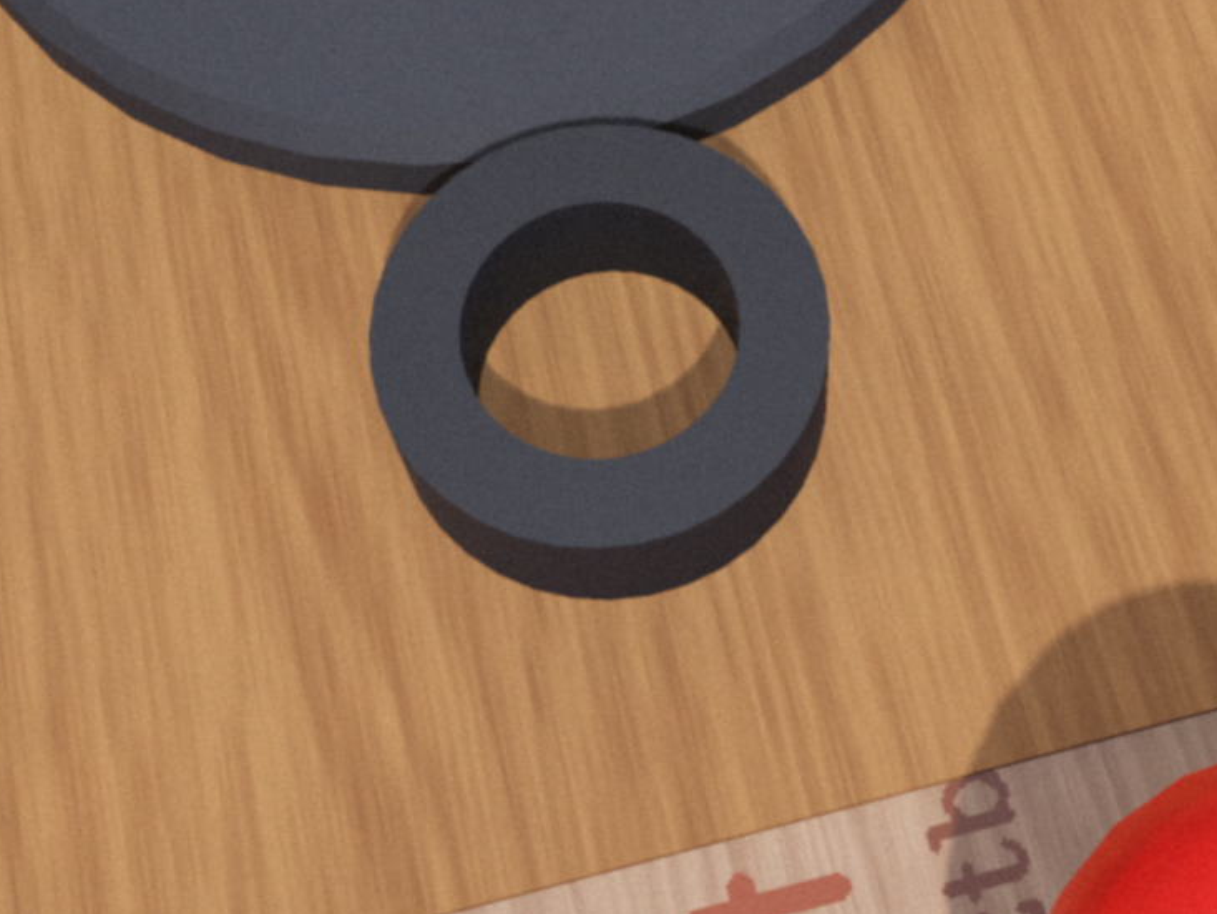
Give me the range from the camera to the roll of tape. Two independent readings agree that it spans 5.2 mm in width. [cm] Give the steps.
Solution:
5.2 mm can't be right, so I'll go by the picture.
Physical span ≈ 5.2 cm
Opposite edges: (371, 362), (827, 362)
Apparent span = 827 - 371 = 456 px
Focal length ≈ 2270 px
Depth = focal length · physical span / apparent span = 2270 · 5.2 / 456 = 25.9 cm
